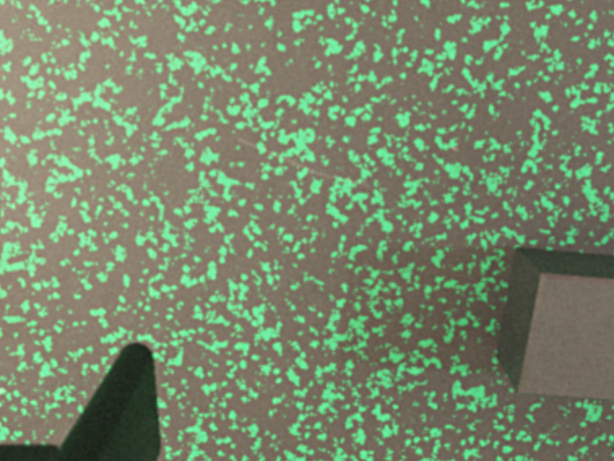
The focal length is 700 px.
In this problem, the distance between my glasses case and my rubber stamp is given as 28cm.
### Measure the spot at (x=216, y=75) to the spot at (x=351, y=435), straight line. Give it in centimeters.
9.4cm.

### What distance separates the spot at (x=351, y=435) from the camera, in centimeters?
17.6cm.

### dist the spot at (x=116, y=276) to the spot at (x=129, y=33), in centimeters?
5.5cm.

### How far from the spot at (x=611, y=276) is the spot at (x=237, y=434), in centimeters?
9.7cm.

